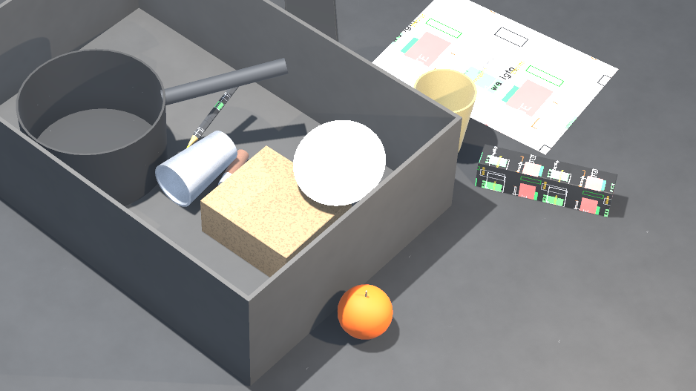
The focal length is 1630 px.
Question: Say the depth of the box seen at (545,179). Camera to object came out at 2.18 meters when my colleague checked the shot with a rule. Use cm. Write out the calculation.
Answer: Distance from the camera ≈ 218.0 cm (your figure)
So the depth is 218.0 cm.
